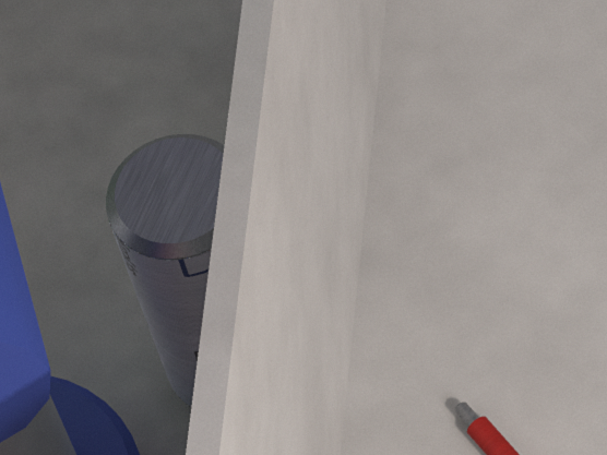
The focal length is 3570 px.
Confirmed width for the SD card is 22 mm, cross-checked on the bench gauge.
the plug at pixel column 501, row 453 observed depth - 1363 mm
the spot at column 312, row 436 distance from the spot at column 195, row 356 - 63 mm
